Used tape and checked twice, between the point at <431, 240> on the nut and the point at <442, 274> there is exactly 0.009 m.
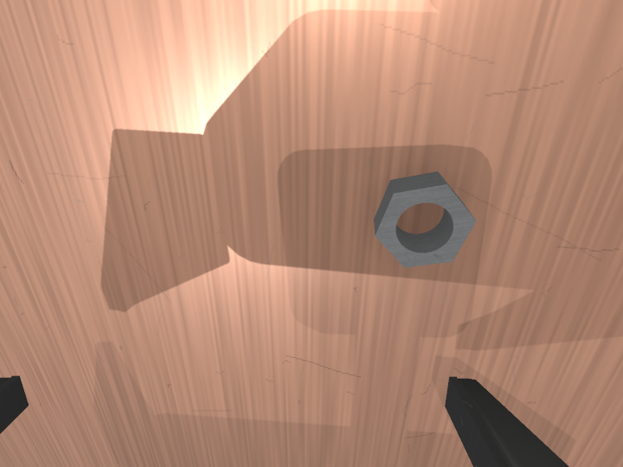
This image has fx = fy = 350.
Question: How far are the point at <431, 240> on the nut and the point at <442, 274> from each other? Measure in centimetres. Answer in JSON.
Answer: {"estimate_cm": 0.9}

